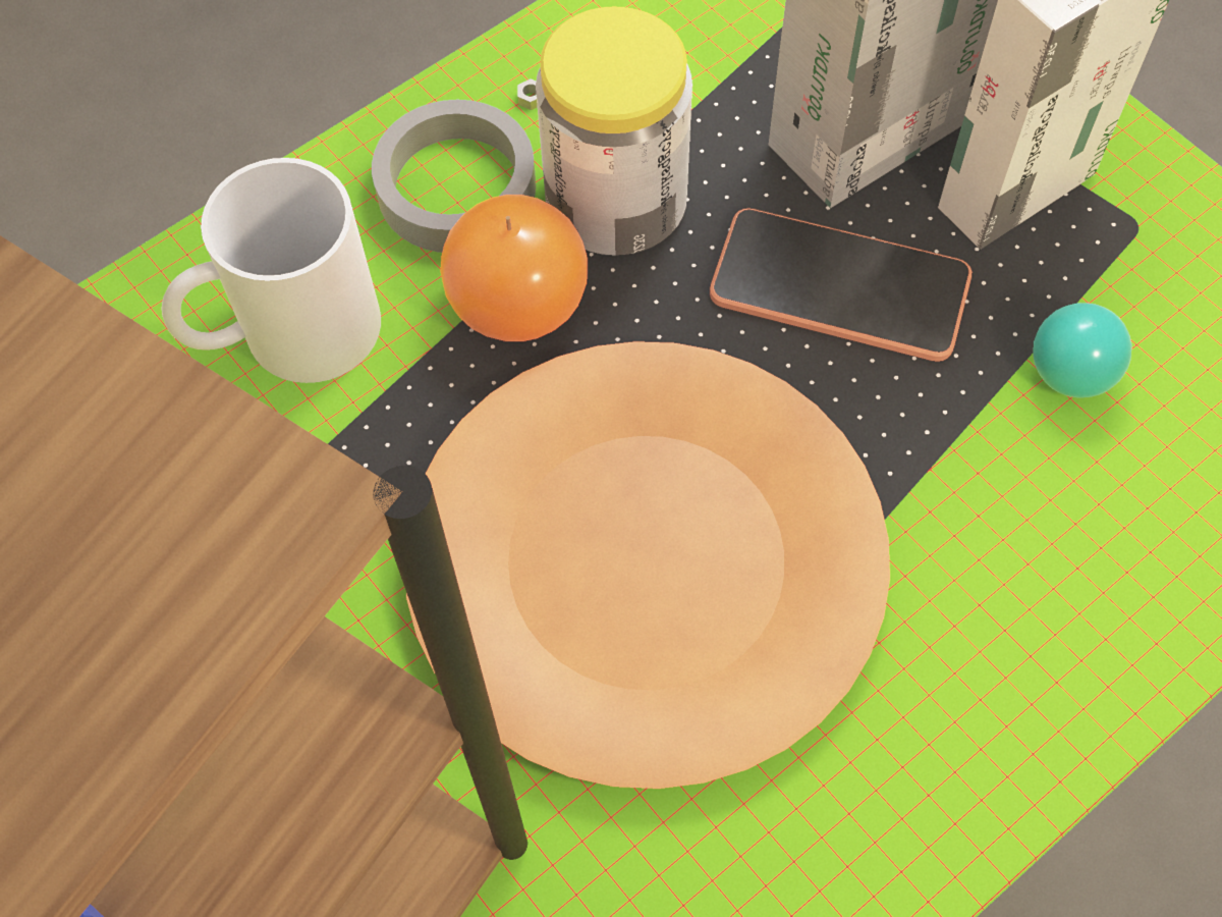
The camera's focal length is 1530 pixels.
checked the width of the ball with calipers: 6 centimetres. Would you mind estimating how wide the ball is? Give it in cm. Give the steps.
Real size = 6.0 cm, as given
No estimate is needed, so the answer is 6.0 cm.
